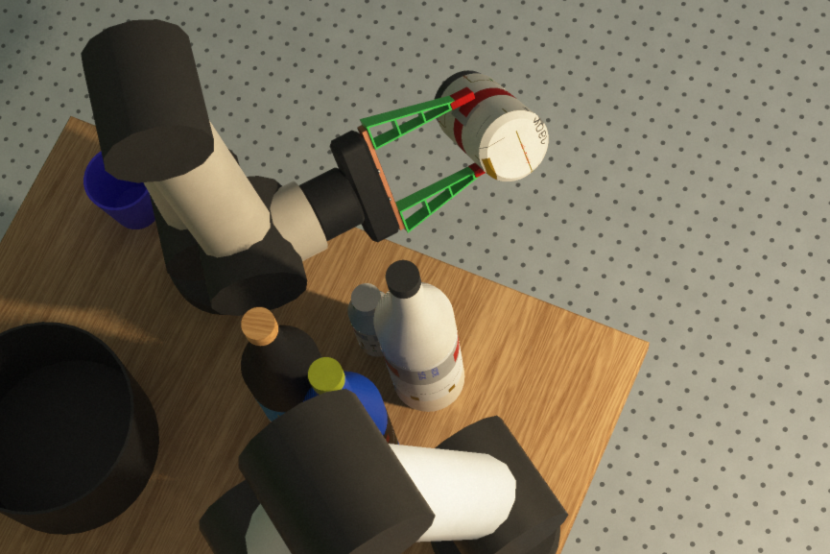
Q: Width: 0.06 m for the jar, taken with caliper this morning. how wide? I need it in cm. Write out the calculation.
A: Physical span = 6.0 cm (from the question)
There's nothing to calculate: the width is 6.0 cm.
